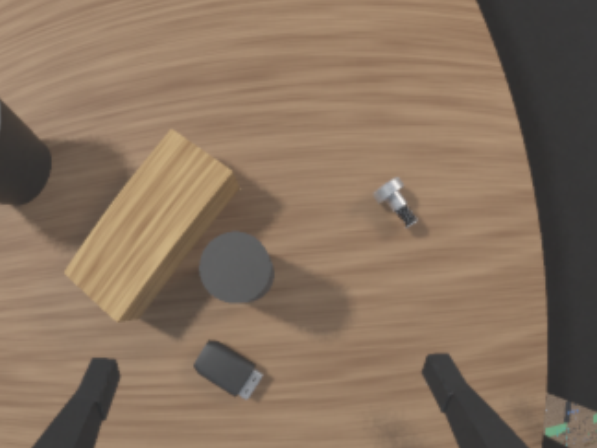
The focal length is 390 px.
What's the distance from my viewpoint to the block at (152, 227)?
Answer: Roughly 232 mm from the viewpoint.
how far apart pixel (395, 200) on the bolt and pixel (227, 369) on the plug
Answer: Just about 161 mm.
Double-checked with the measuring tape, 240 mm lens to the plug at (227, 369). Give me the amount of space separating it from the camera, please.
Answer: The stated value is 240 mm.
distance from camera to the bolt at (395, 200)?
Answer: Depth: 260 mm.
